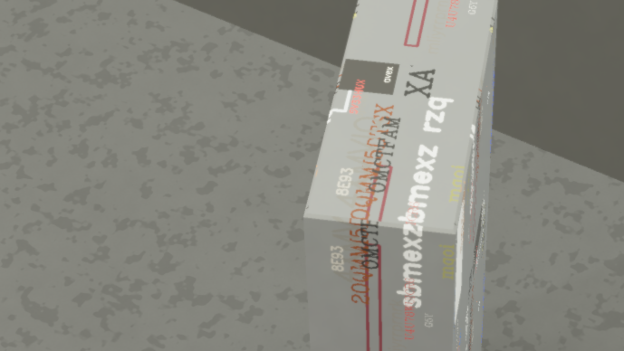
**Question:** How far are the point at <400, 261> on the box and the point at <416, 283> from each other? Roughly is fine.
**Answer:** About 1 centimetre

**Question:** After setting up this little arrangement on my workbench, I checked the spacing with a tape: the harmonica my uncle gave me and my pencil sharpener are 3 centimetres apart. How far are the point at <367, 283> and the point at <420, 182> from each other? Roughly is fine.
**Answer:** About 3 centimetres

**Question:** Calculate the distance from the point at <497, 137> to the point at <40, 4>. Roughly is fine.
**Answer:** About 20 centimetres

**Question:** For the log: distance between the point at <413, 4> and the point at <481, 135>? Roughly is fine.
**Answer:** About 4 centimetres

